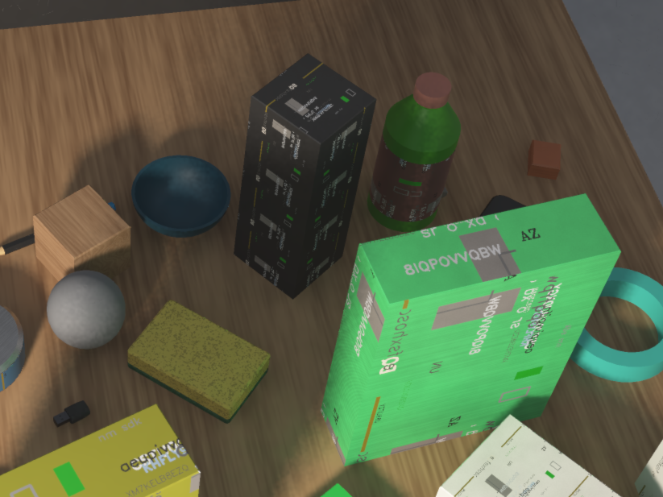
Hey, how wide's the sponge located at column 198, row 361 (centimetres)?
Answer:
~7 centimetres
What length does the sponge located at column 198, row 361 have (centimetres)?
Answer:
~10.6 centimetres
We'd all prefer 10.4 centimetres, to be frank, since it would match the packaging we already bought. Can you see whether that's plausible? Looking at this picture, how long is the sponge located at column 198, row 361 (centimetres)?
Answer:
~10.6 centimetres
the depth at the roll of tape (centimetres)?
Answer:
~119.3 centimetres
